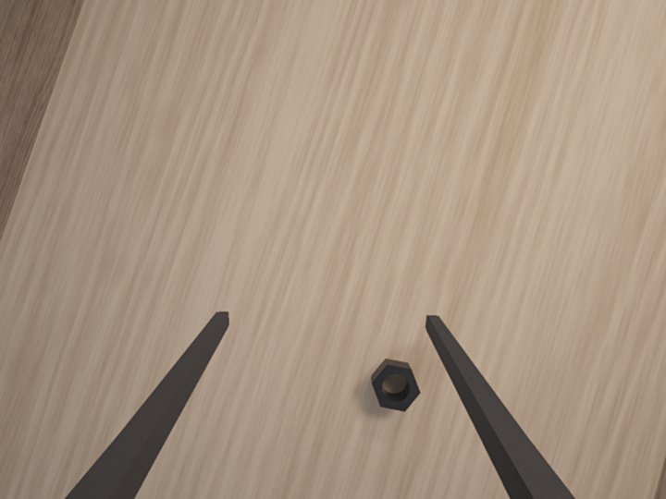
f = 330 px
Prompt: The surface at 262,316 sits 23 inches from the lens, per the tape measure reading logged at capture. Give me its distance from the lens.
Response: 23 inches.

